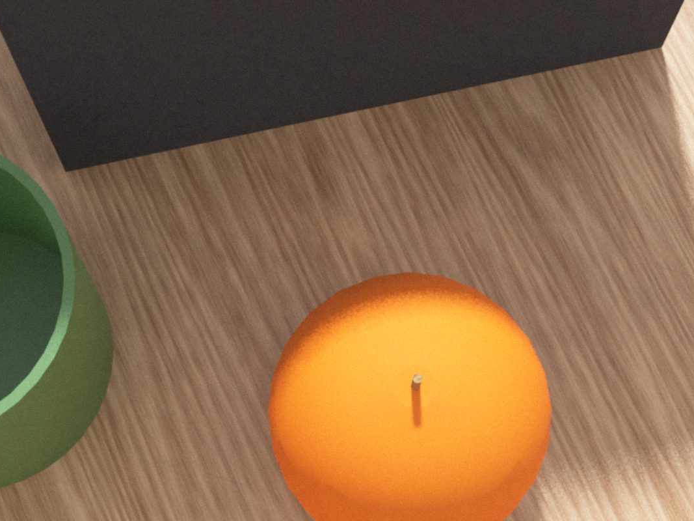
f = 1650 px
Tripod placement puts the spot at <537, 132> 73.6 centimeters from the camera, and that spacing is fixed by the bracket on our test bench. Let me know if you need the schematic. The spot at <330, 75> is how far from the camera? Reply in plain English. Relative to the camera, the spot at <330, 75> sits at a depth of 69.1 centimeters.
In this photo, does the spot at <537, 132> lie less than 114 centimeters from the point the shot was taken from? yes
